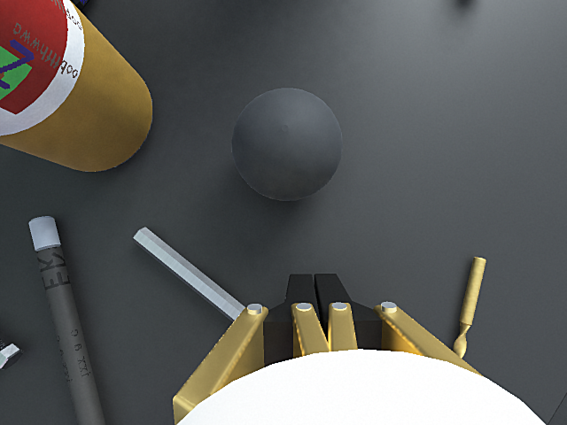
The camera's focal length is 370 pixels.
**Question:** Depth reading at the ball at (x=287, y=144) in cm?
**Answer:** 12.2

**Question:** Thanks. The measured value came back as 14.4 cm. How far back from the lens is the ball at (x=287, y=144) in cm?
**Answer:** 14.4

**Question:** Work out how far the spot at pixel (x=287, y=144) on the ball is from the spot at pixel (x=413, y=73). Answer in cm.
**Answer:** 9.8

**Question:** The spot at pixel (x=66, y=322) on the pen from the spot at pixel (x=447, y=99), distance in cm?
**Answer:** 22.4

